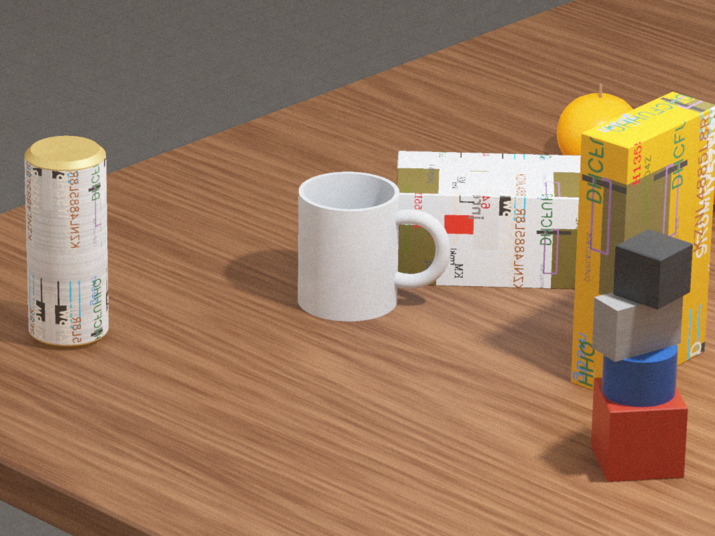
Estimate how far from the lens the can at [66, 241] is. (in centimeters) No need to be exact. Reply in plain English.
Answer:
238 cm.
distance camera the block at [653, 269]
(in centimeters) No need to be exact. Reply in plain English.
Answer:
Estimated at 221 cm.
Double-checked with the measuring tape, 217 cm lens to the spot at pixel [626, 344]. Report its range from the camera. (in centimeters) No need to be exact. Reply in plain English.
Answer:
Based on your figure, 217 cm.
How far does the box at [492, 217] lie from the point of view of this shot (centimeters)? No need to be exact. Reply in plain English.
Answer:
The depth is 243 cm.
